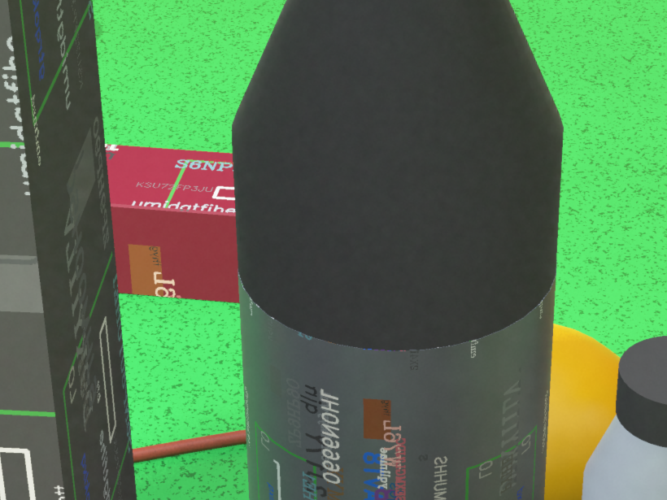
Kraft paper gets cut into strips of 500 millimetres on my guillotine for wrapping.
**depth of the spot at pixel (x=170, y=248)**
715 millimetres

